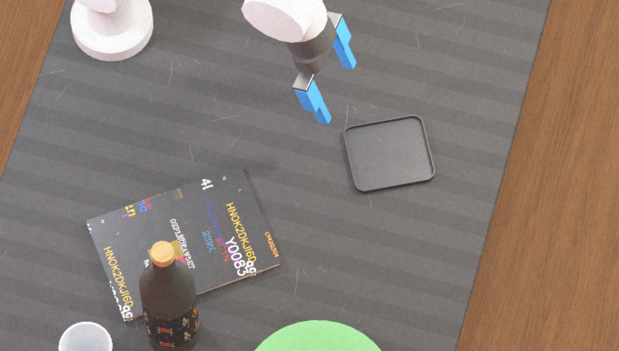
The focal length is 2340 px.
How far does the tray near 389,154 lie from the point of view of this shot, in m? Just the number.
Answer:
3.45
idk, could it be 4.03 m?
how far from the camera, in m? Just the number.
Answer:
3.45
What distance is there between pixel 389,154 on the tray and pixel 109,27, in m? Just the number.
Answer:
0.46
